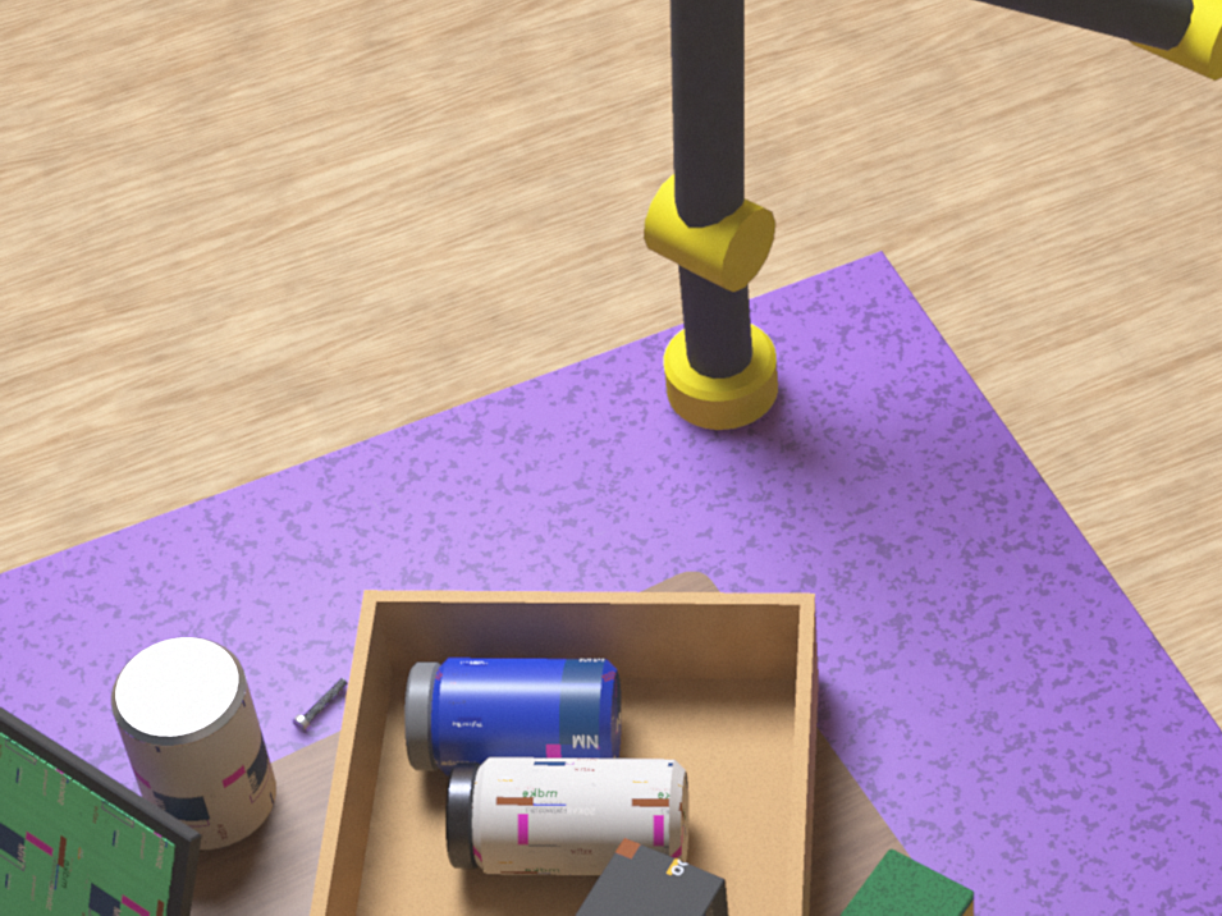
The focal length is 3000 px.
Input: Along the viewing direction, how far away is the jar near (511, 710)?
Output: Around 168 centimeters.
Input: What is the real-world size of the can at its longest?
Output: Around 13 centimeters.
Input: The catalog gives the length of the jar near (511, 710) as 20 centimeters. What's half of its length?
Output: 10 centimeters.
